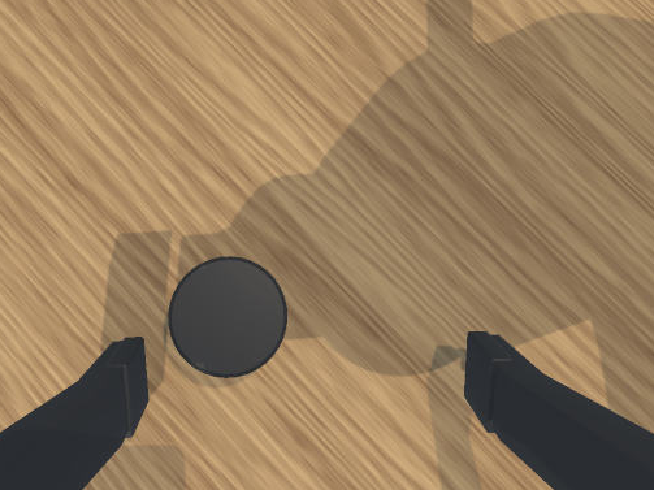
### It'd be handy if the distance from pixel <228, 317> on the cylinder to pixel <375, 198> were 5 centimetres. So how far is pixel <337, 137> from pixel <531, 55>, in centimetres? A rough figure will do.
9 centimetres

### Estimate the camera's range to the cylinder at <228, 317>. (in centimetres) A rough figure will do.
16 centimetres

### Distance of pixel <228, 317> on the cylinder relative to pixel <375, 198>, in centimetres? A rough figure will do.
7 centimetres

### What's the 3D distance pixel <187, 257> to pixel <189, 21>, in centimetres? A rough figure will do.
9 centimetres

